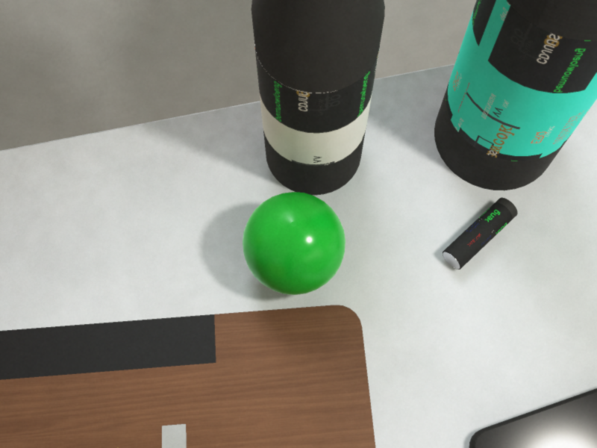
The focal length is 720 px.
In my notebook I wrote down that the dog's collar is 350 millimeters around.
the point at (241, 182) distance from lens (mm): 441
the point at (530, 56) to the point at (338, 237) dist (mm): 131
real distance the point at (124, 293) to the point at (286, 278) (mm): 104
